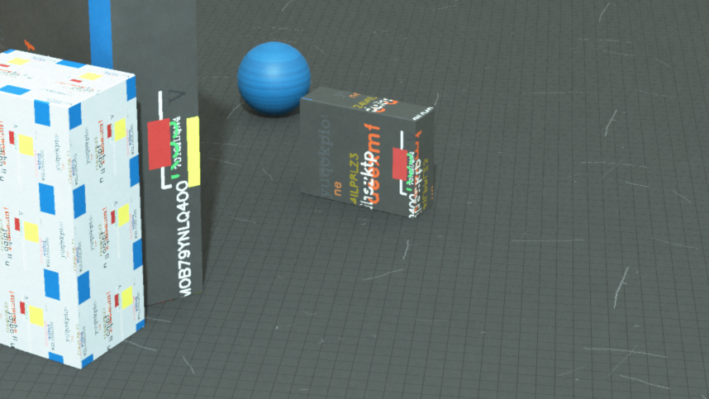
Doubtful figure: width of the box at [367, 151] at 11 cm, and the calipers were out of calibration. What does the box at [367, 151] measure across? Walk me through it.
Distance ≈ 119.0 cm
Edge pixels: (300, 139), (433, 165)
Size in the image = √((433 − 300)² + (165 − 139)²) = 136 px
Focal length ≈ 1770 px
True size = distance × size in the image ÷ focal length = 119.0 × 136 ÷ 1770 = 9.1 cm
